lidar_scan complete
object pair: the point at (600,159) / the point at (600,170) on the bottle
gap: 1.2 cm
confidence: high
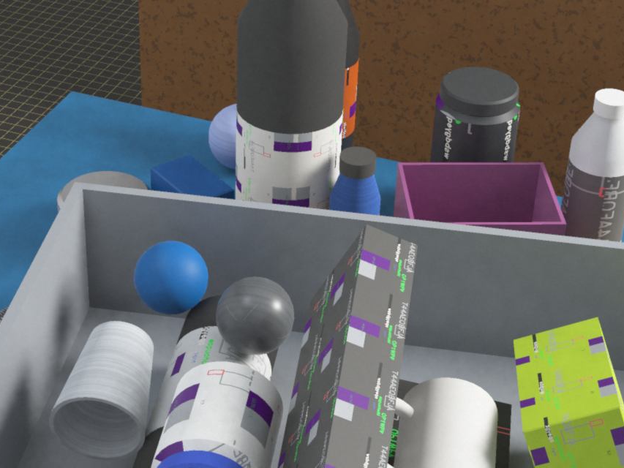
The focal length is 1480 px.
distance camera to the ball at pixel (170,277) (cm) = 125.3
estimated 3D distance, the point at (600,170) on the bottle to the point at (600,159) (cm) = 1.2
